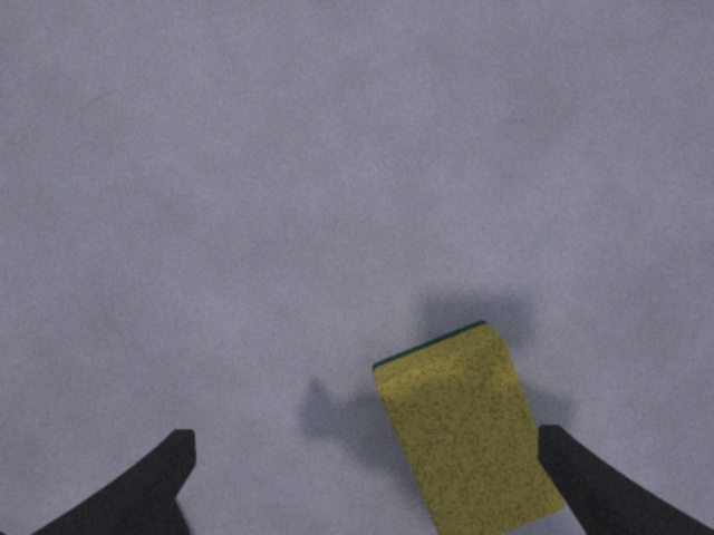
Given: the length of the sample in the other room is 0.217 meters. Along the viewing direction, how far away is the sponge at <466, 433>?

0.251 meters

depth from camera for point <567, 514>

0.297 meters

